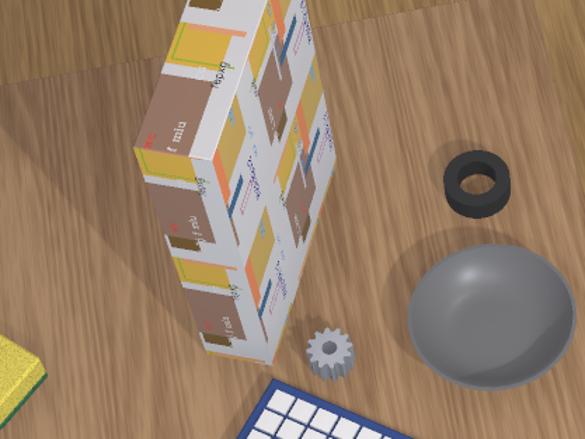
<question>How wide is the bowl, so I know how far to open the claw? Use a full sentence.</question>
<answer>Width-wise, the bowl comes in at 0.4 ft.</answer>
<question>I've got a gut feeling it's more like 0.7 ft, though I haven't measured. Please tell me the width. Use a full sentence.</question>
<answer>The true width of the bowl is 0.4 ft.</answer>
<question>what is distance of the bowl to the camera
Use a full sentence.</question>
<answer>The distance from the camera to the bowl is 5.2 ft.</answer>
